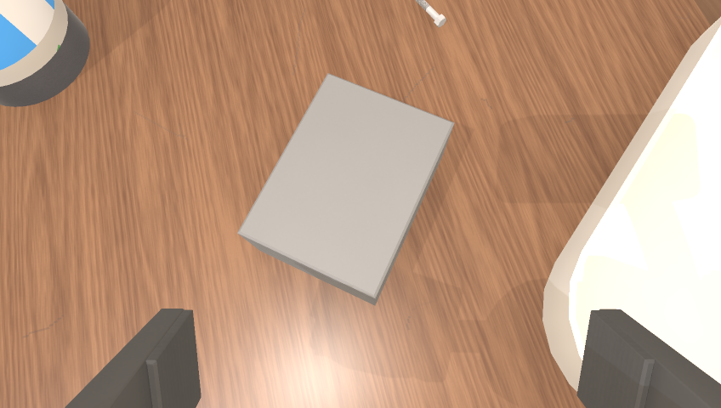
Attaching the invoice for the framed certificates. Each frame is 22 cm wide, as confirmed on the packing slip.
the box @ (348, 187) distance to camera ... 14 cm
